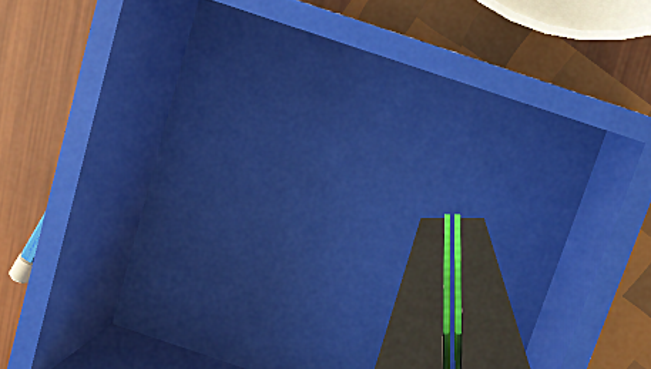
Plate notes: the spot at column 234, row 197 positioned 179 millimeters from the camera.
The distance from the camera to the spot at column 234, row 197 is 179 millimeters.
